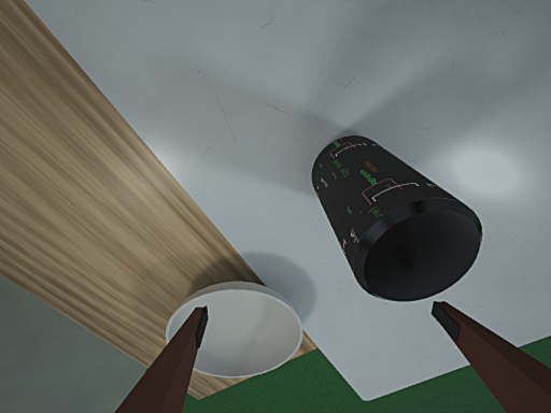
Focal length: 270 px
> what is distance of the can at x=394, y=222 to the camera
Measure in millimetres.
123 millimeters
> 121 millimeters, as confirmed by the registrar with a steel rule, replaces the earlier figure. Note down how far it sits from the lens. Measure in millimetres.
121 millimeters
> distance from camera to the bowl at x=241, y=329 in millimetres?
322 millimeters
